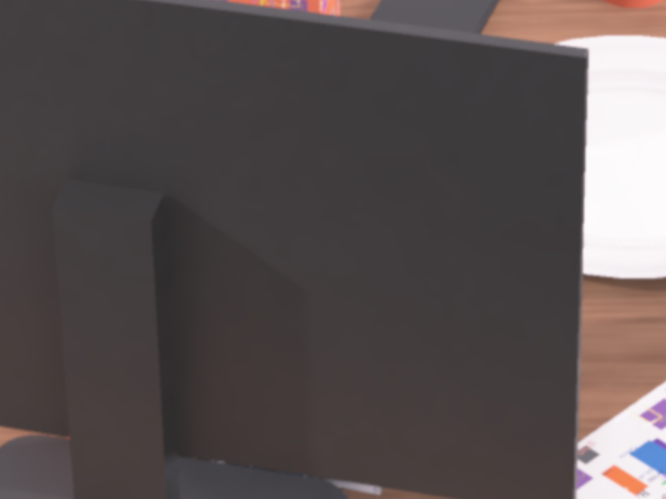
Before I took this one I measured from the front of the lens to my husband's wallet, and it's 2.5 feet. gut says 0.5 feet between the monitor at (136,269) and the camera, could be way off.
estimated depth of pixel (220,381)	7.4 feet
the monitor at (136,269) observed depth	7.2 feet
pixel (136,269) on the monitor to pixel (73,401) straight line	0.4 feet
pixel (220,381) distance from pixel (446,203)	0.6 feet
